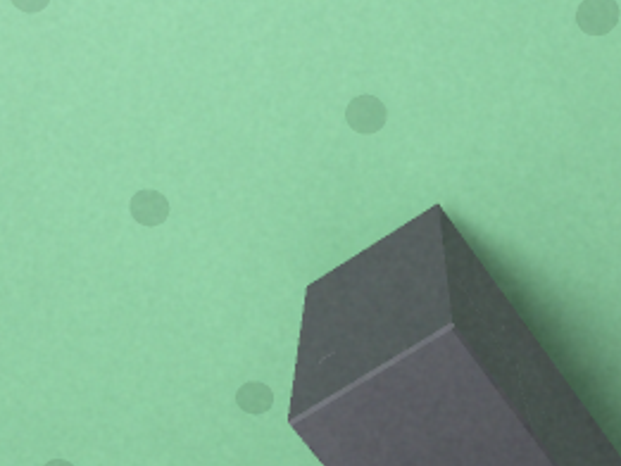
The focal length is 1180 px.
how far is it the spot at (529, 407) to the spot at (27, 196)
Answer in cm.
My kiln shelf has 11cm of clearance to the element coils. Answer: 12.6
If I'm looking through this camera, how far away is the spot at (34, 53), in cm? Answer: 26.4
